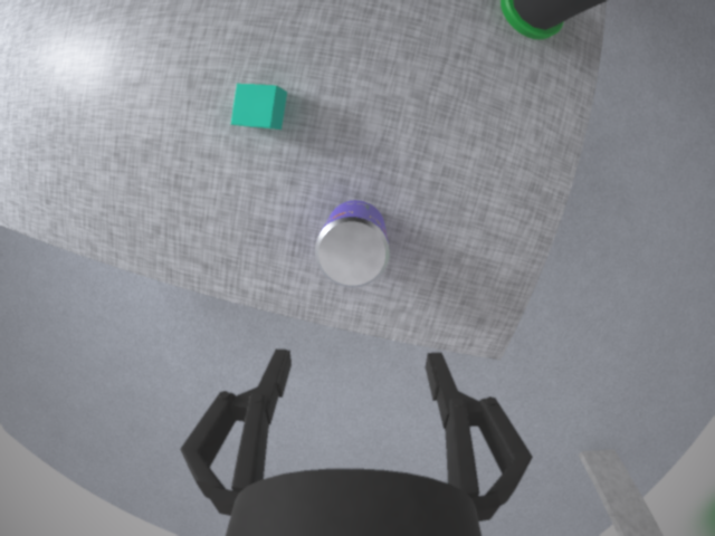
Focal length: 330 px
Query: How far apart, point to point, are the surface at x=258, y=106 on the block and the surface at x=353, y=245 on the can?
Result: ~19.1 centimeters.
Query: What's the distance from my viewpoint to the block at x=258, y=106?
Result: ~32.9 centimeters.
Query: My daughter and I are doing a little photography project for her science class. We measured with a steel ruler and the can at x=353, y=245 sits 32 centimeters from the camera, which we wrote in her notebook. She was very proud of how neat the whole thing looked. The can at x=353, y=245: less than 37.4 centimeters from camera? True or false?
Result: True.
